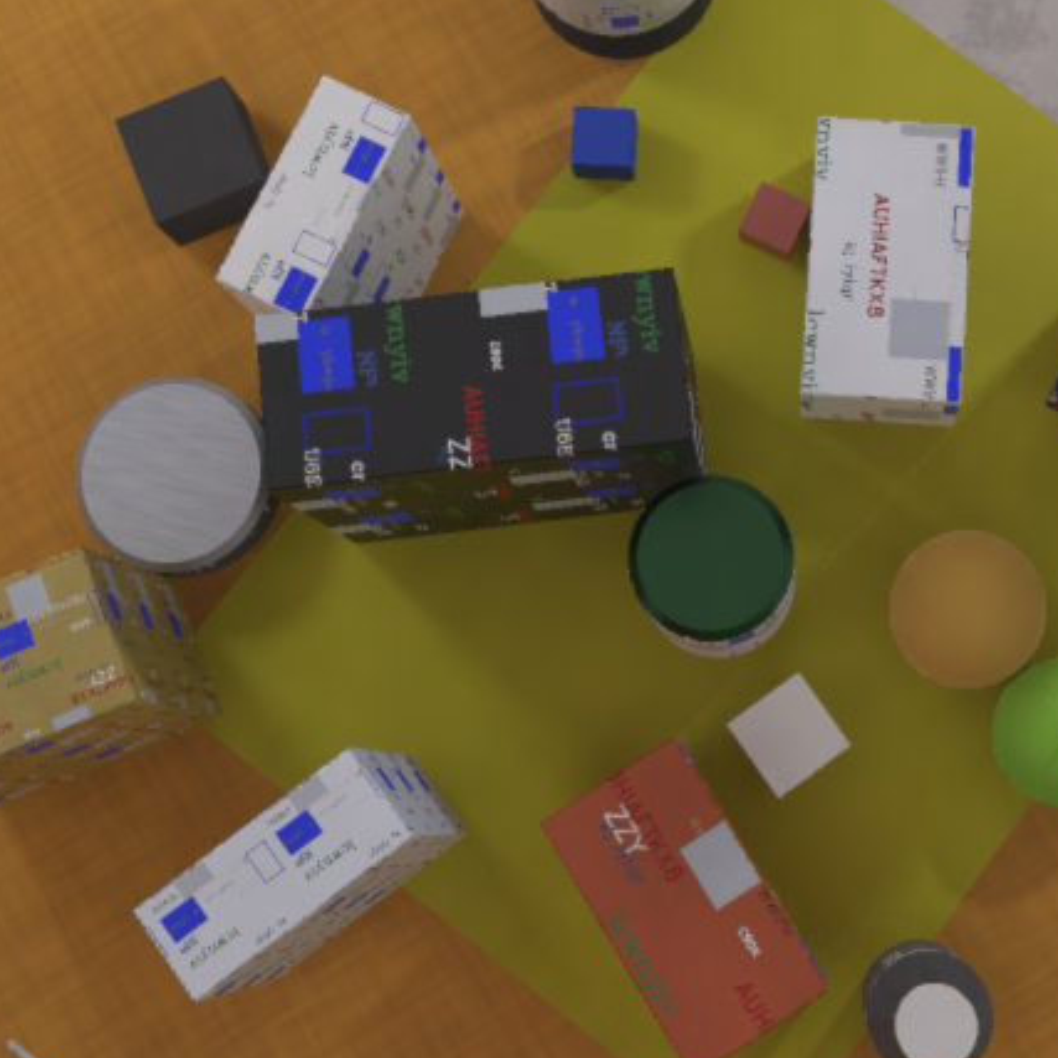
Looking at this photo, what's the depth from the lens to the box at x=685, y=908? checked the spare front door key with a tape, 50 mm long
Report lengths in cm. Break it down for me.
Real size ≈ 11.6 cm
Opposite edges: (607, 780), (763, 1034)
Apparent size = sqrt((763 - 607)^2 + (1034 - 780)^2) = 298 px
Focal length ≈ 2750 px
Depth = focal length * real size / apparent size = 2750 * 11.6 / 298 = 107.0 cm
